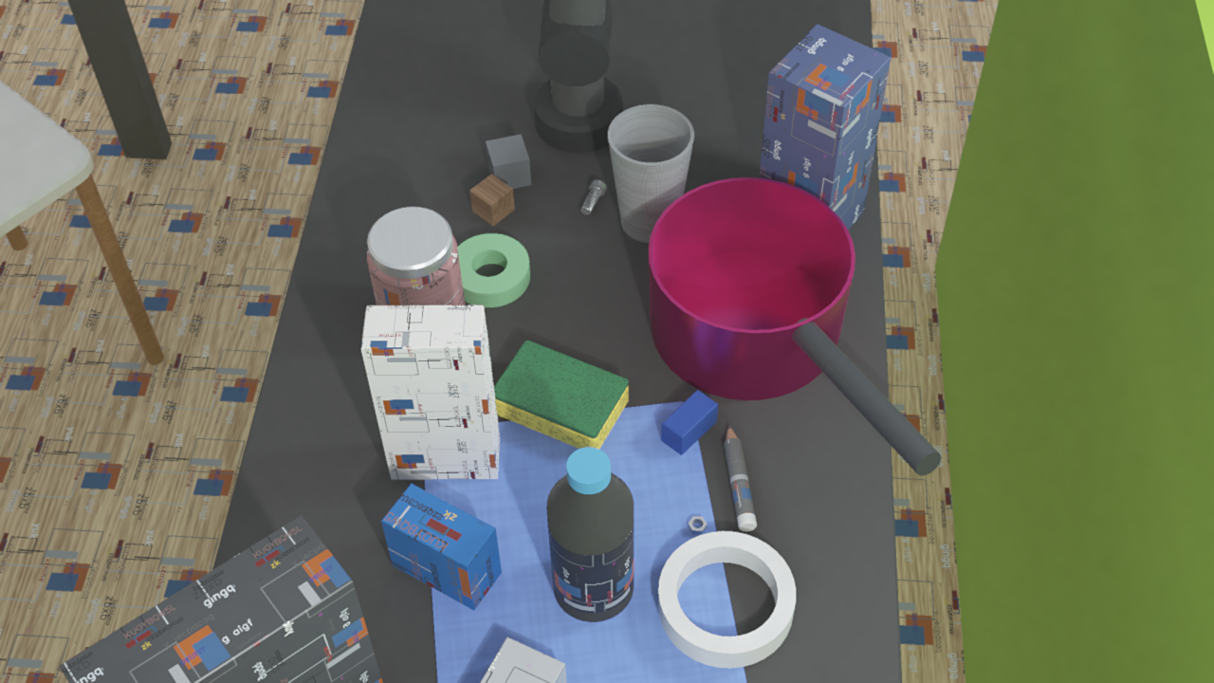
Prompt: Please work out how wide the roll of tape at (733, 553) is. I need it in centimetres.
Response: 10.2 centimeters

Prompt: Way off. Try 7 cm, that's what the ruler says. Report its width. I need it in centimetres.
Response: 7 centimeters

